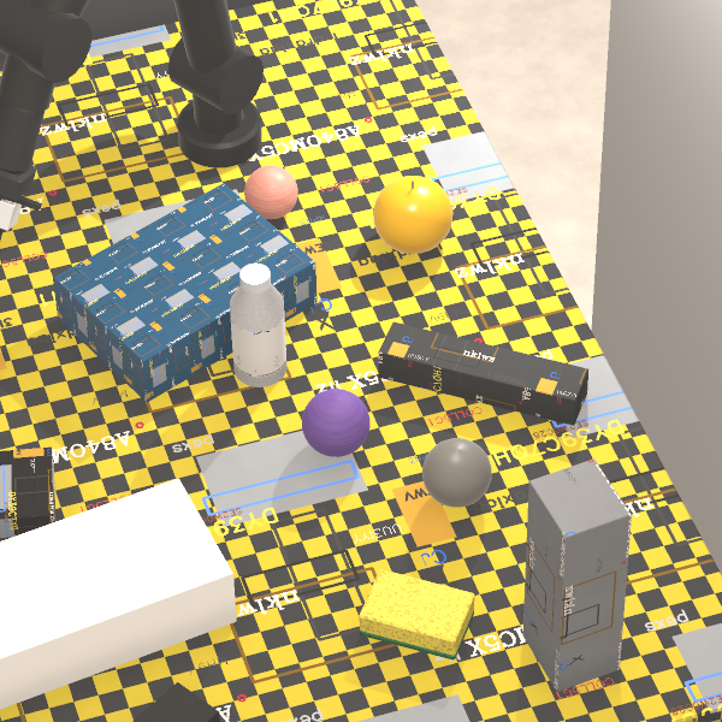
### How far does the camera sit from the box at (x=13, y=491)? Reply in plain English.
Somewhere near 9.4 feet.

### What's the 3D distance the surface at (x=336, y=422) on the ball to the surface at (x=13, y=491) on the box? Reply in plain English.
Roughly 1 foot.

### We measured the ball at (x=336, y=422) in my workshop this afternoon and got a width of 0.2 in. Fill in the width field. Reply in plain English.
0.2 in can't be right. It looks like about 0.2 feet.

